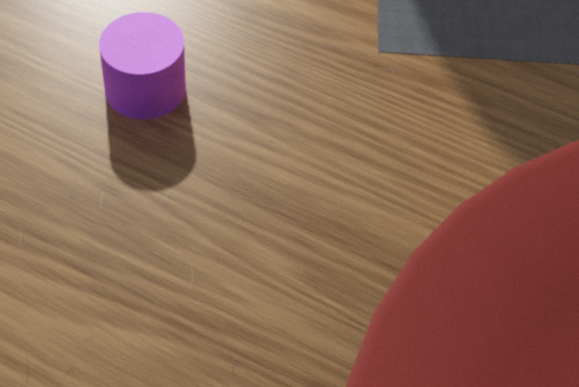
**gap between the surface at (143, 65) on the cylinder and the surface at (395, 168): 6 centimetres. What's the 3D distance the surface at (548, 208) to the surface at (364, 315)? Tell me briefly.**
Straight line: 4 centimetres.

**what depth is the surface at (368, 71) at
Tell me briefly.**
The depth is 25 centimetres.

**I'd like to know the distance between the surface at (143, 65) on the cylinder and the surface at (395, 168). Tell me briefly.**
The answer is 6 centimetres.

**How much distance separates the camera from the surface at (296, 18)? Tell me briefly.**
The camera is 26 centimetres from the surface at (296, 18).

